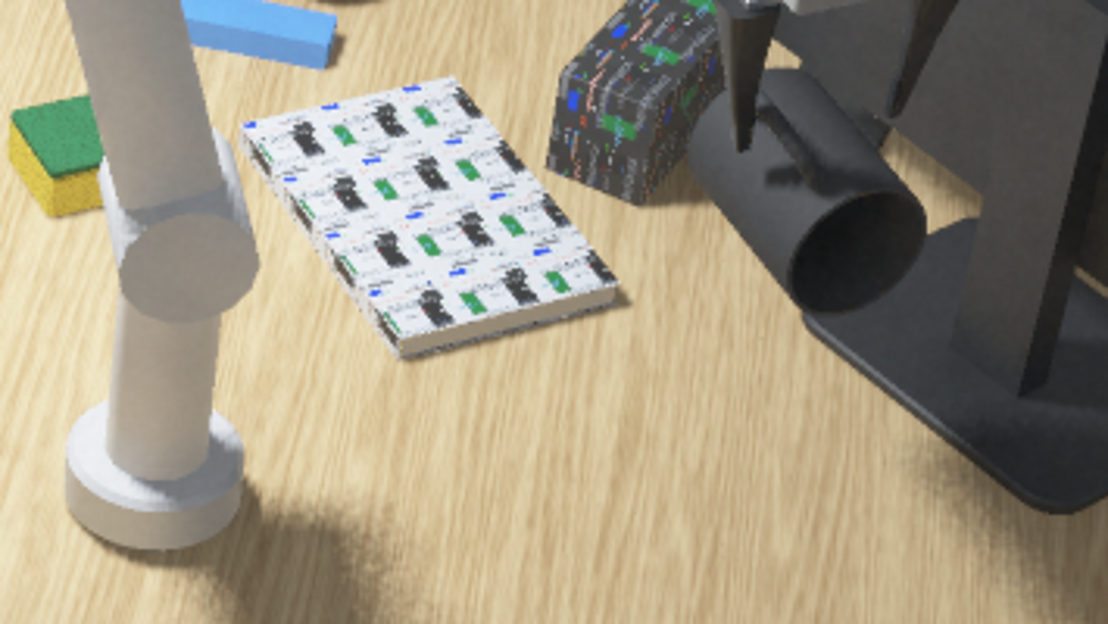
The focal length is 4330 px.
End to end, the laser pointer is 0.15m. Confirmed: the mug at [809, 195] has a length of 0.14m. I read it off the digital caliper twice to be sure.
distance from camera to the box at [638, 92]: 3.09m.
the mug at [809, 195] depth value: 2.72m.
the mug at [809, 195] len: 0.14m.
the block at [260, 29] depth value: 3.21m.
